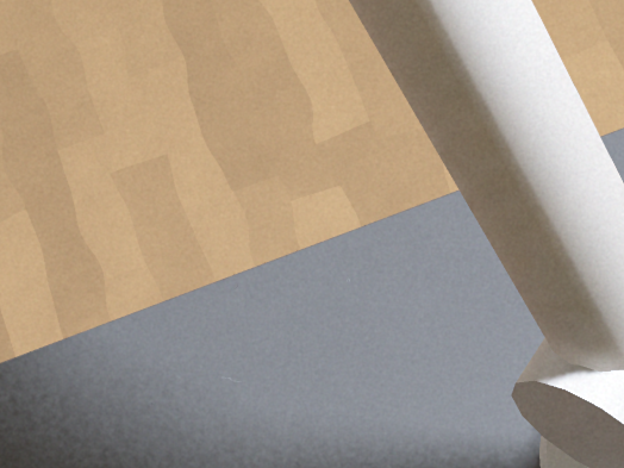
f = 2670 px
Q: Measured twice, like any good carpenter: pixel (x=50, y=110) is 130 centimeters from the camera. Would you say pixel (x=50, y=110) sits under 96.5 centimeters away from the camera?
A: No.
